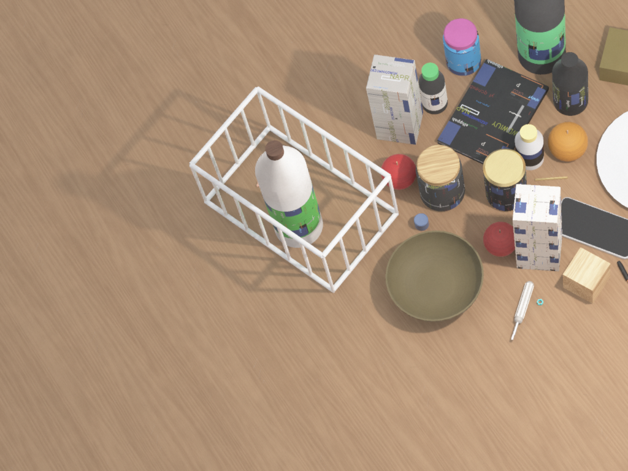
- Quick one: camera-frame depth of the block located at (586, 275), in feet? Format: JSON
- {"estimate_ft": 11.5}
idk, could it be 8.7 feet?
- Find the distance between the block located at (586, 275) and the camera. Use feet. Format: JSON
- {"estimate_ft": 11.5}
